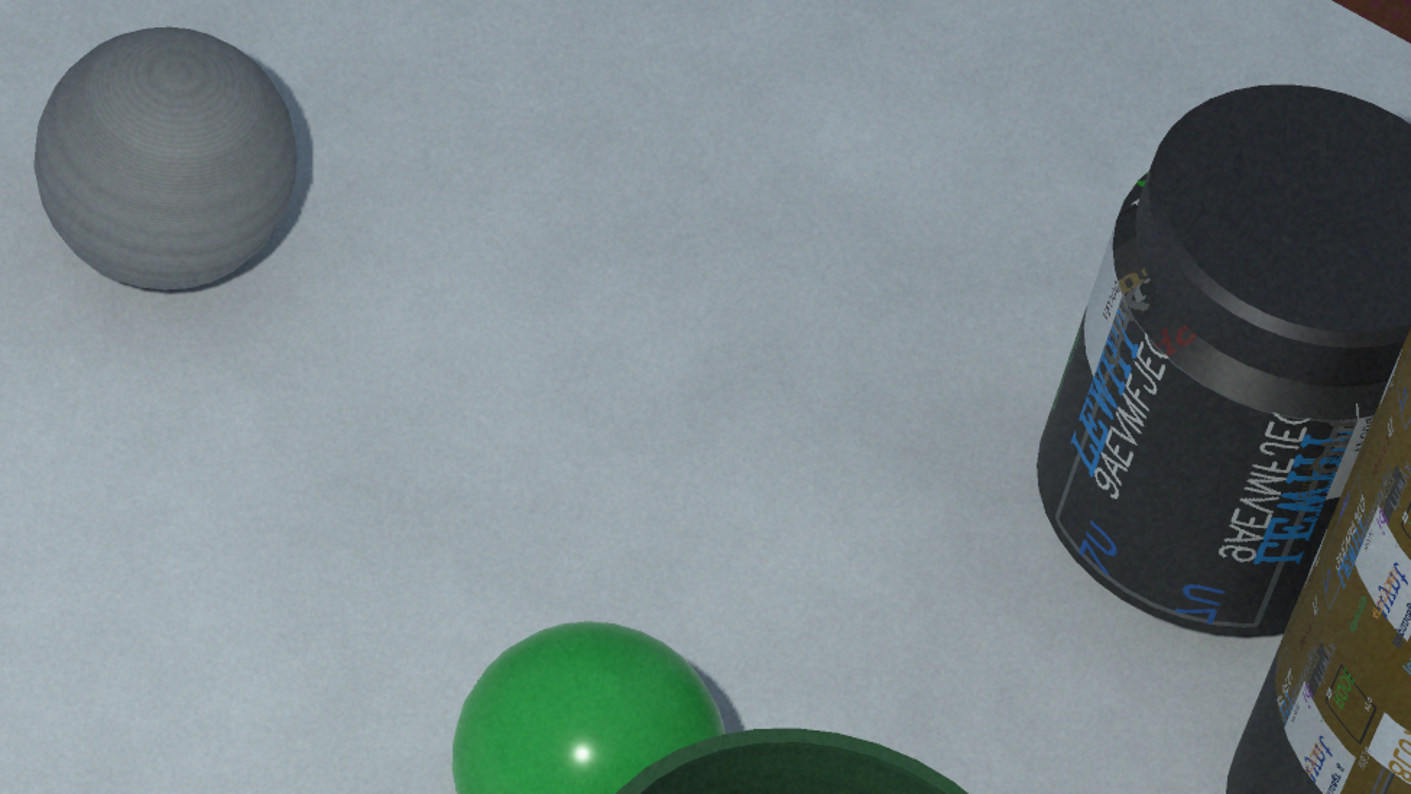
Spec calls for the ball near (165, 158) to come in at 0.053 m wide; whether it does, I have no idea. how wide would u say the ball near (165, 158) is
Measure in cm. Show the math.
Distance from the camera ~ 111.3 cm
Edge pixels: (48, 99), (282, 217)
Size in pixels = sqrt((282 - 48)**2 + (217 - 99)**2) = 262 px
Focal length ~ 5670 px
Actual size = distance from the camera * size in pixels / focal length = 111.3 * 262 / 5670 = 5.1 cm
